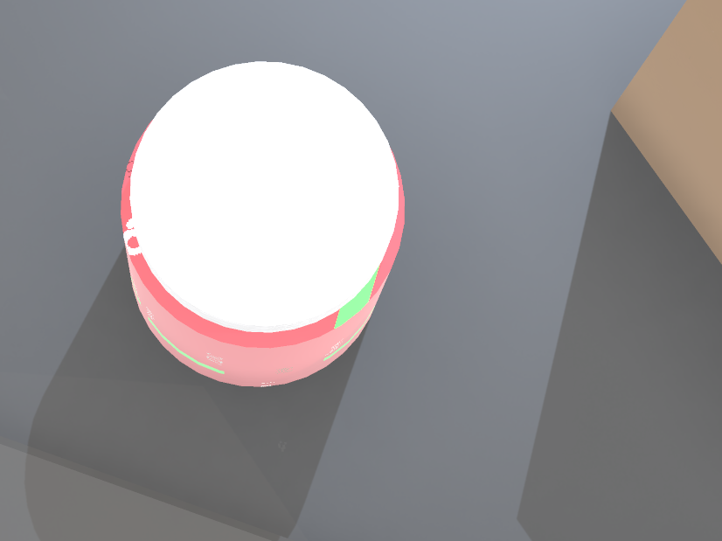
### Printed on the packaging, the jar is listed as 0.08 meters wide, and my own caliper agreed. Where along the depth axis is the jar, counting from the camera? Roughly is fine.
0.73 meters

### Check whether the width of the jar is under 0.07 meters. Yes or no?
no

